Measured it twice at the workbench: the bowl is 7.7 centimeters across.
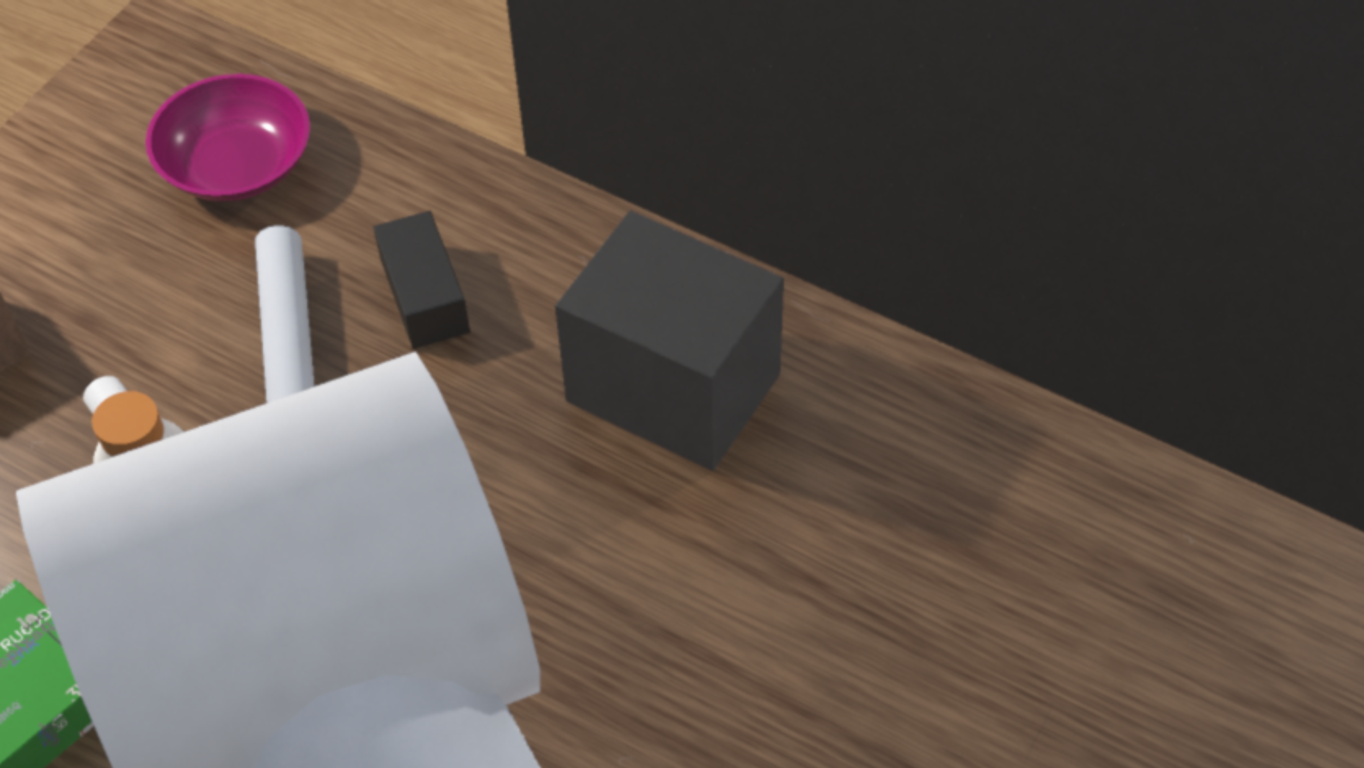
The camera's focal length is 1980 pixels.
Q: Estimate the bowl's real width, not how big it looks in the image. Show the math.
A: True span = 7.7 cm (as stated)
No estimate is needed, so the answer is 7.7 cm.
